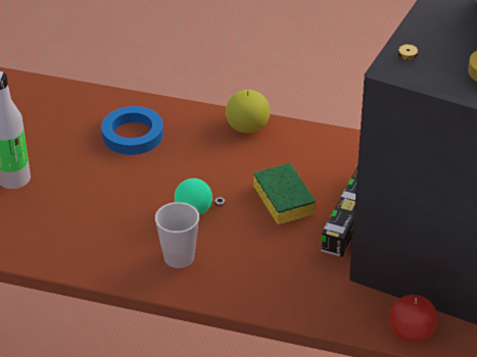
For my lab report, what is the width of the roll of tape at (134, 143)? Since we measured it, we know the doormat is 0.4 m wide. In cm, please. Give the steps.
Distance ≈ 253.0 cm
Edges: (102, 130), (162, 130)
Apparent size = 162 - 102 = 60 px
Focal length ≈ 1360 px
Actual size = distance * apparent size / focal length = 253.0 * 60 / 1360 = 11.2 cm
